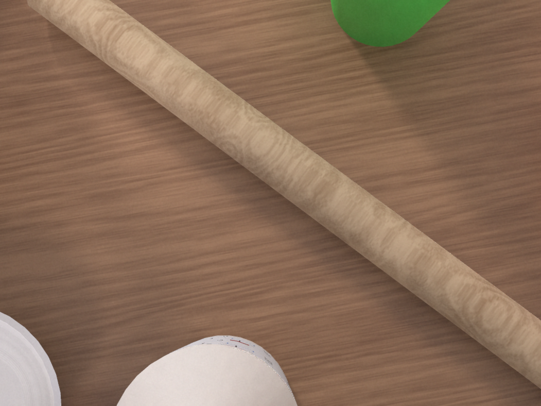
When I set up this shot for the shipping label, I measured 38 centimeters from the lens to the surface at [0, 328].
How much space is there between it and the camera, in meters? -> 0.38
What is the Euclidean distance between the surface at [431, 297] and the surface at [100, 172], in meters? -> 0.155
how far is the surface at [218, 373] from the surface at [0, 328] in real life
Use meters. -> 0.157
